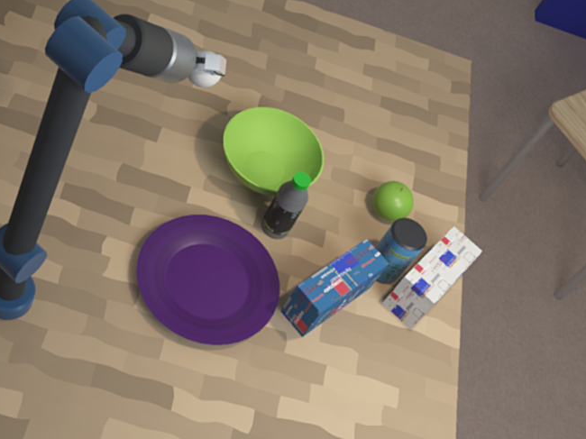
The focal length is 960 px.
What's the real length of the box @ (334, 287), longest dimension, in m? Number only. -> 0.19
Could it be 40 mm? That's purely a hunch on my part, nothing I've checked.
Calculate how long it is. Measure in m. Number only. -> 0.19
